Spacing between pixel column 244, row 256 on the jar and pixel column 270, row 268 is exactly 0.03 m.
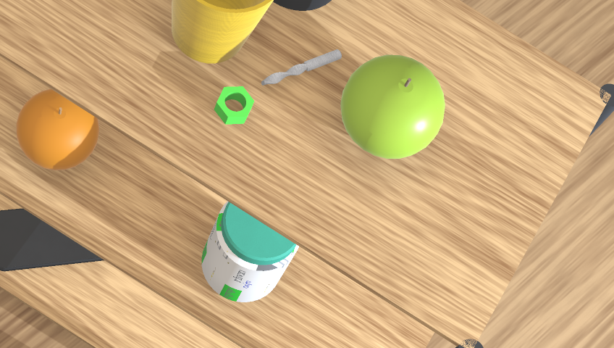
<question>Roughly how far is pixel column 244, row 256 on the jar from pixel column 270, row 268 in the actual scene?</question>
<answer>0.03 m</answer>
